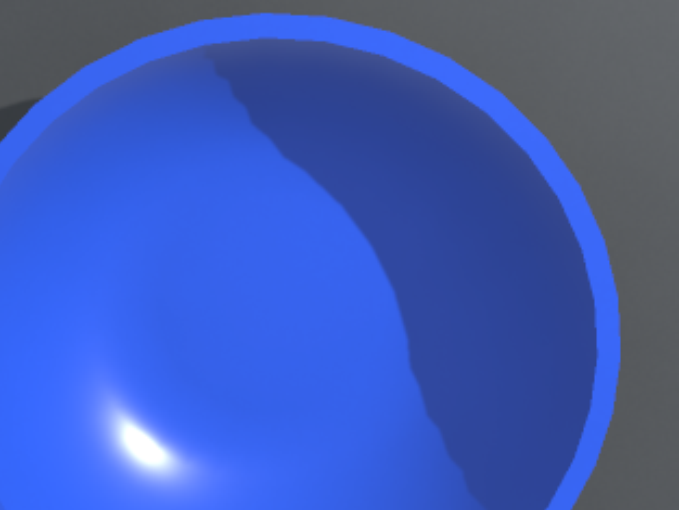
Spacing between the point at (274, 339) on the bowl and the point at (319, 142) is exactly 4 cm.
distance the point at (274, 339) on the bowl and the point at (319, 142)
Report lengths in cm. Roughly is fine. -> 4 cm
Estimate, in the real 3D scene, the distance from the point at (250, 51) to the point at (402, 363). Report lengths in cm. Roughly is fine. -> 7 cm
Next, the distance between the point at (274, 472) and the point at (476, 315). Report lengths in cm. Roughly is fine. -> 5 cm
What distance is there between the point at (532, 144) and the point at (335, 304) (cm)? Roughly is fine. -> 6 cm
